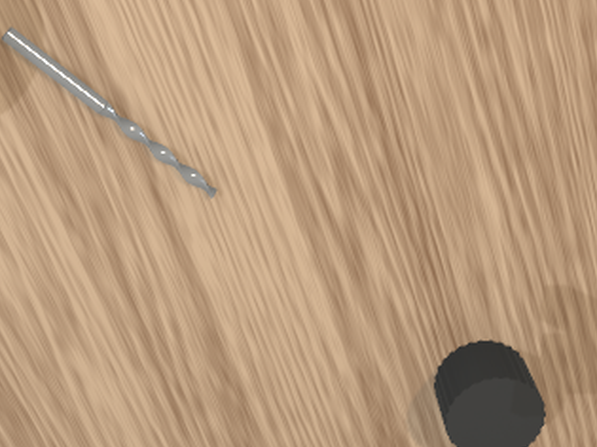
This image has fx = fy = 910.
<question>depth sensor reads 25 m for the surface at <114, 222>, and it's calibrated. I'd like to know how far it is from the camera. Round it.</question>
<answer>About 25 centimeters, going by the photo. Is 25 m a typo?</answer>
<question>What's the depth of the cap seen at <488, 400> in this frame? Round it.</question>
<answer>26 centimeters</answer>
